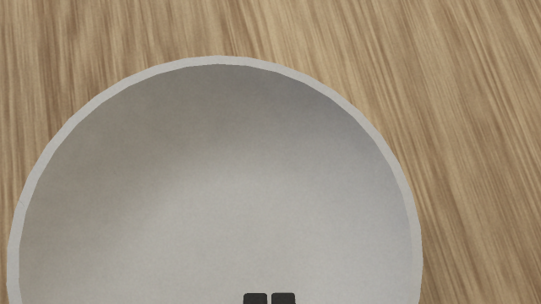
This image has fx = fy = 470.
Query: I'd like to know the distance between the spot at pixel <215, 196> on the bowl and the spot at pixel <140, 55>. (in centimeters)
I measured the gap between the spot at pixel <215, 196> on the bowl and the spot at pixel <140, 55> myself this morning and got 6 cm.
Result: 6
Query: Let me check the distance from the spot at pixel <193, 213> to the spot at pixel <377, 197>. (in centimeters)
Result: 5.7
